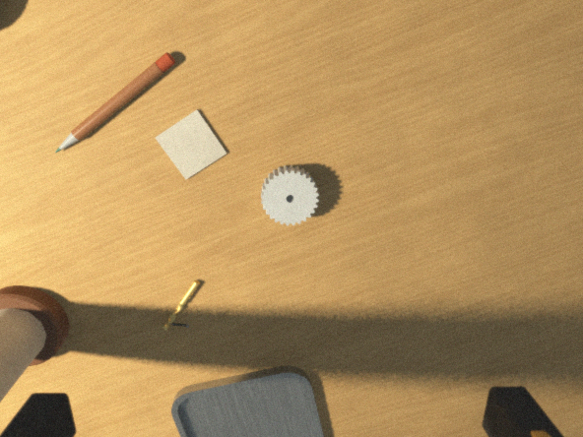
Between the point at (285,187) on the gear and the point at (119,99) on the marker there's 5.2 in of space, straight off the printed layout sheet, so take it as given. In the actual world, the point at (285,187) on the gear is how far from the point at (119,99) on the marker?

5.2 in

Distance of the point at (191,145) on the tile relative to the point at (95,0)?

4.4 in

